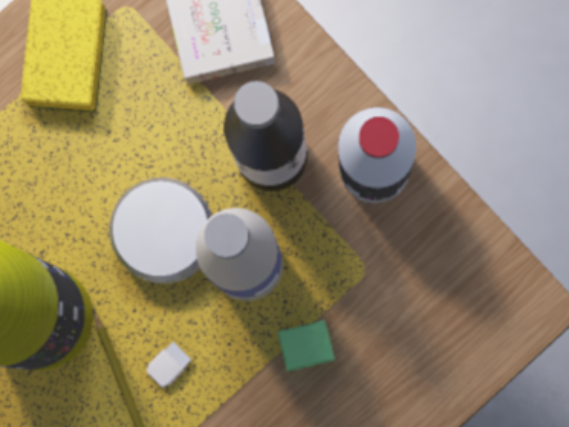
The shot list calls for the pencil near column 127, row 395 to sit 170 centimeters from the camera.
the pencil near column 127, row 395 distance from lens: 124.2 centimeters
